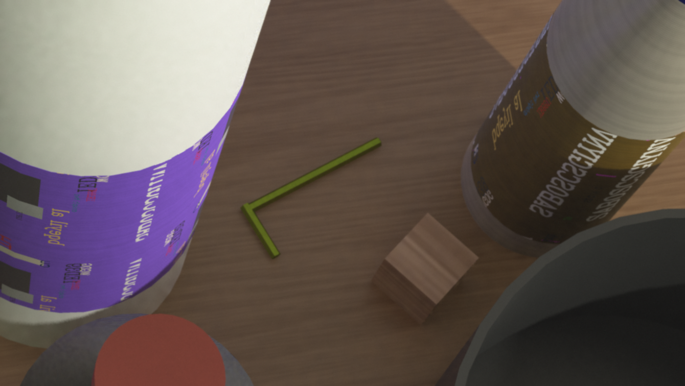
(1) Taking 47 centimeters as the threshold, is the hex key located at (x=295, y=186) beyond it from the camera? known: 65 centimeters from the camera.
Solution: yes
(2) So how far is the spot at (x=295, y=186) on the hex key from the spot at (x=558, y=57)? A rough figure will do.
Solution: approximately 13 centimeters
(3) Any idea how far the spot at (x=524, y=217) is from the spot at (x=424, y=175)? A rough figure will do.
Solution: approximately 5 centimeters
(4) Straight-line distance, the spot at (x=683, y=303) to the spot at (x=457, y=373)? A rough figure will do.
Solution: approximately 13 centimeters
